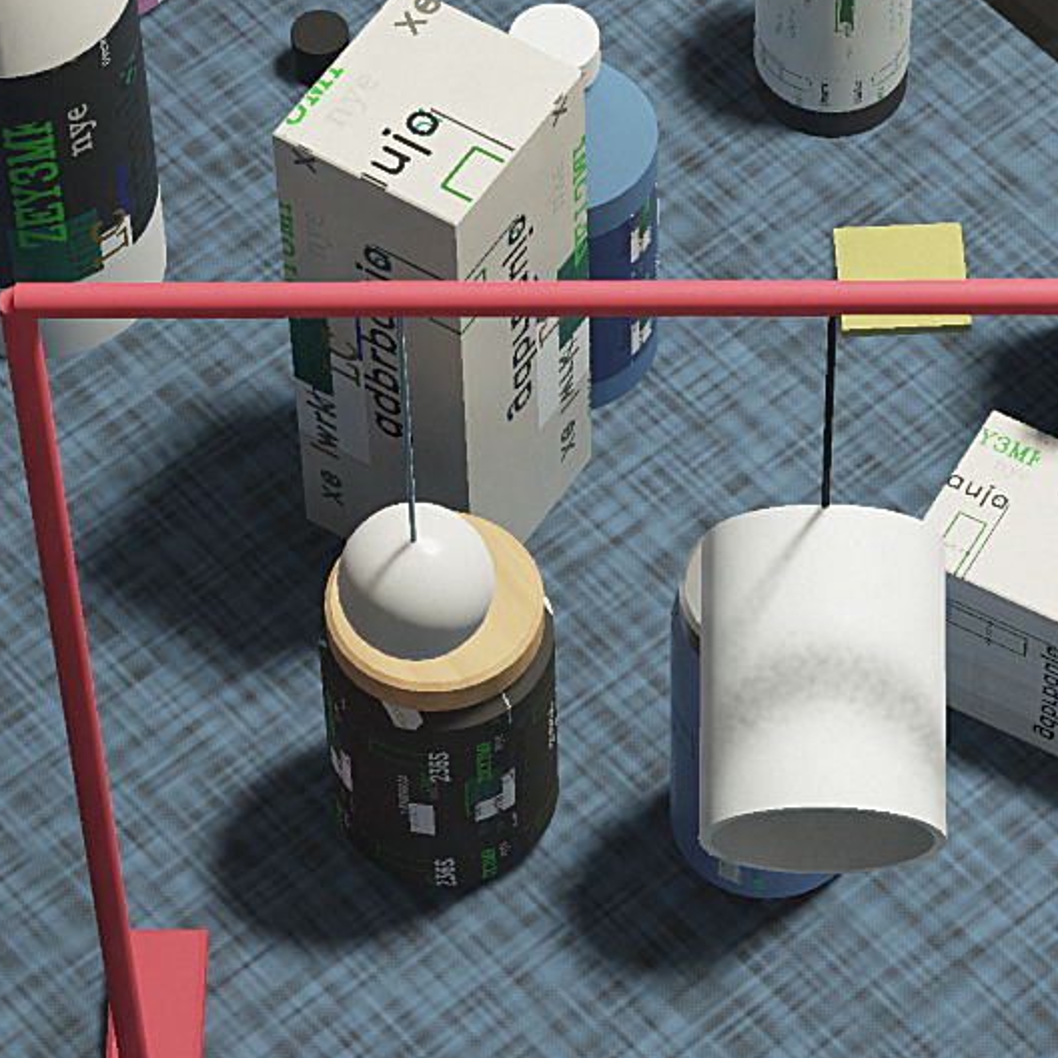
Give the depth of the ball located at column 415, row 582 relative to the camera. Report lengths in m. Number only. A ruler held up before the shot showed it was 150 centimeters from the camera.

1.5

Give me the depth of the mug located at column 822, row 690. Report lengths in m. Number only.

1.47

